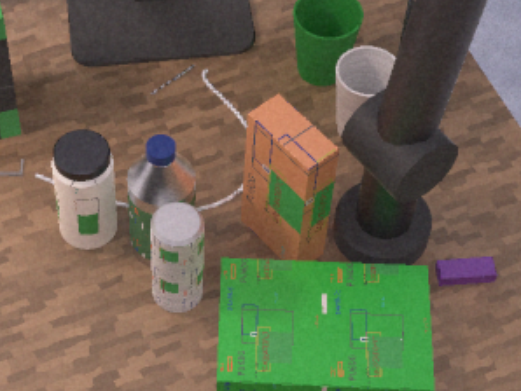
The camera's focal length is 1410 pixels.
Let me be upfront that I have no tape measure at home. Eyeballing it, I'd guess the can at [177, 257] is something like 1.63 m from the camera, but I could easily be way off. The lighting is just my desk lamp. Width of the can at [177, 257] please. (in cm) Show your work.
Distance ≈ 140.1 cm
Edges: (152, 257), (201, 257)
Apparent size = 201 - 152 = 49 px
Real size = distance × apparent size / focal length = 140.1 × 49 / 1410 = 4.9 cm
